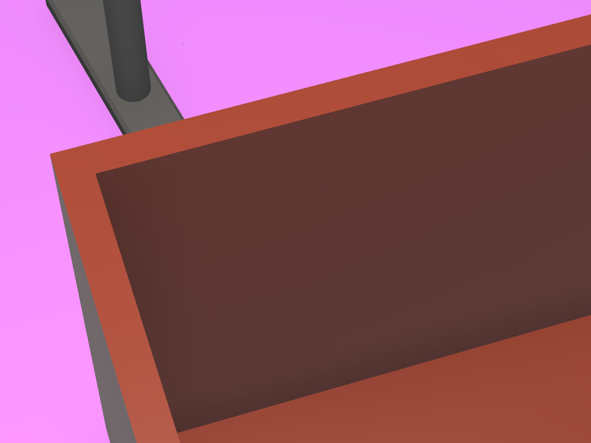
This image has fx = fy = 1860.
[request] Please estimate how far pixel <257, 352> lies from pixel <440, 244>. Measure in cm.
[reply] About 9.6 centimetres, straight-line.
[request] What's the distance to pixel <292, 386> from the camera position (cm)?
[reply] I'd say 85.5 centimetres.
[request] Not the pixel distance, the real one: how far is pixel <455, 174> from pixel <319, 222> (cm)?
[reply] Looks like 5.8 centimetres.
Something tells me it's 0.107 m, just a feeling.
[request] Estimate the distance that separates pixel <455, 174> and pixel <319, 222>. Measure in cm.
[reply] Roughly 5.8 centimetres.
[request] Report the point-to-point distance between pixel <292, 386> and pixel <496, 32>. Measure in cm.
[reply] Around 24.6 centimetres.
